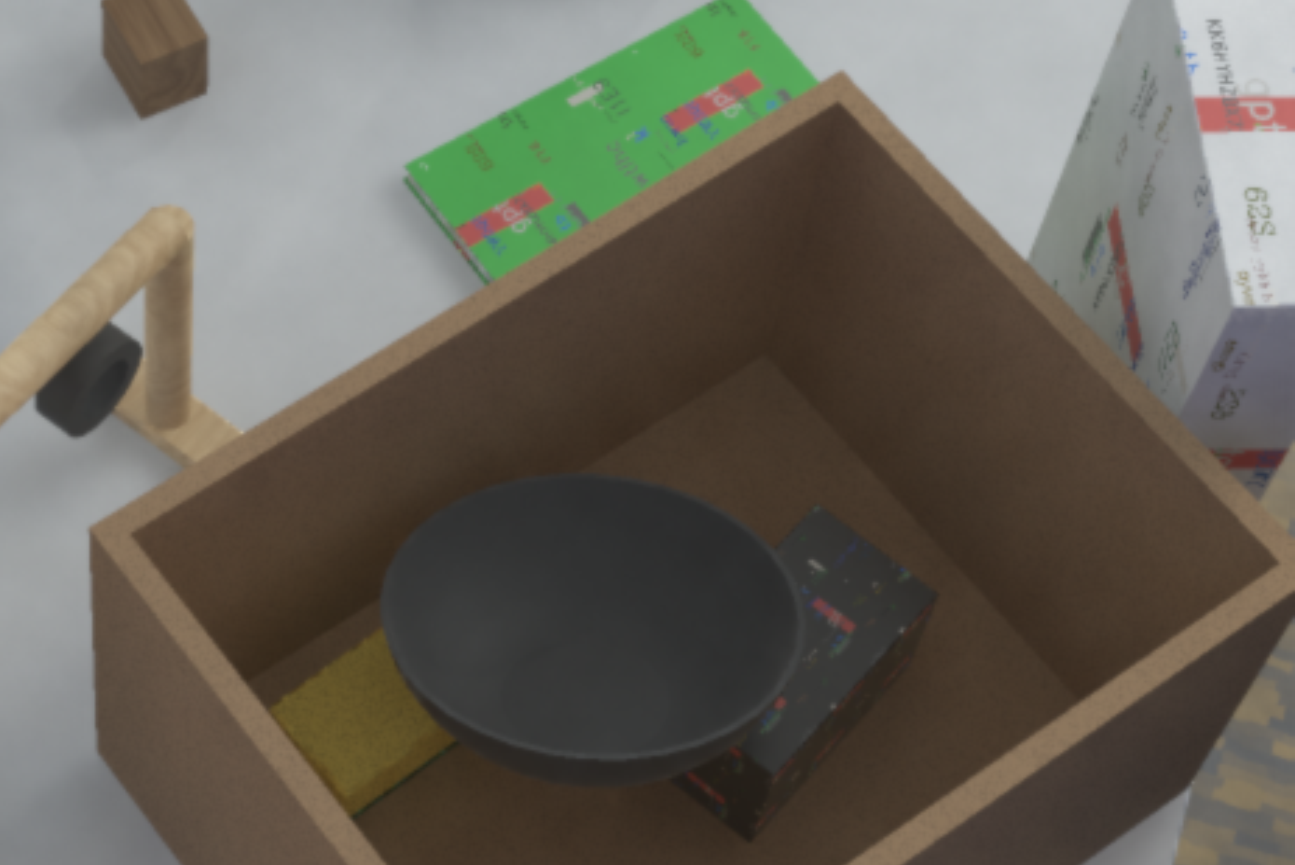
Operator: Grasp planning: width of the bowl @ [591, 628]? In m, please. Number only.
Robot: 0.18
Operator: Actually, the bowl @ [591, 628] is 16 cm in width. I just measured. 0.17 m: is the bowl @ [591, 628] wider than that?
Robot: No.
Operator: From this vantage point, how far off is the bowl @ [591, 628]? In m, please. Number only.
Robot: 1.41
